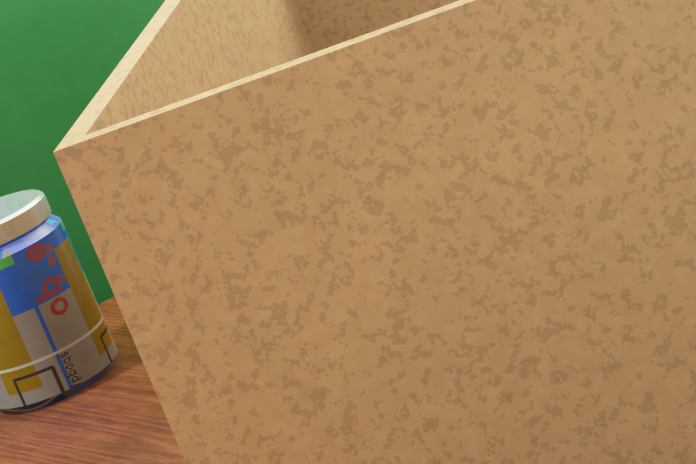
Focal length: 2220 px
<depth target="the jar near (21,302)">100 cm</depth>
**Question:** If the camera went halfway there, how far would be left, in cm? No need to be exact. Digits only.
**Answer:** 50

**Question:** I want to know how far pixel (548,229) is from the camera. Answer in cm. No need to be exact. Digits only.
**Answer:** 62

